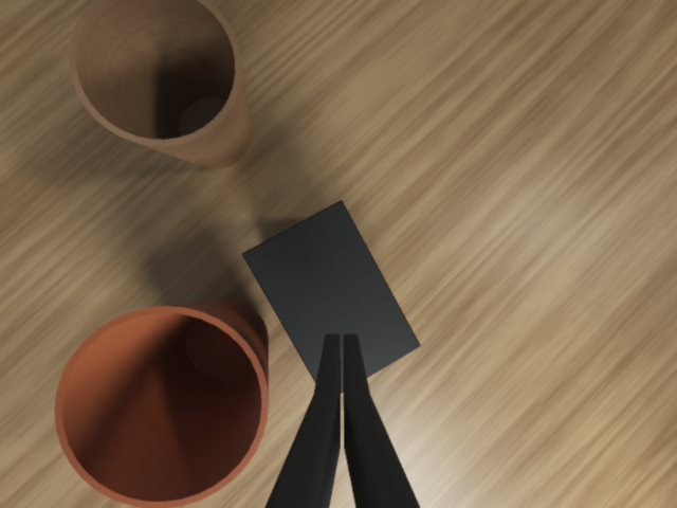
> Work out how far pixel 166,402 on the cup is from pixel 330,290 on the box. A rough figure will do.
It's about 0.12 m.
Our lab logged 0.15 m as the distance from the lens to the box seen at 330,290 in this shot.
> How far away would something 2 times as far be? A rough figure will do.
That comes to 0.3 m.
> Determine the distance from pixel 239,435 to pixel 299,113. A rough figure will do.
I get 0.22 m.
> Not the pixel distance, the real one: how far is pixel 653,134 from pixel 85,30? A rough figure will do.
0.41 m
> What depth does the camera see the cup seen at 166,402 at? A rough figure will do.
That's 0.18 m.
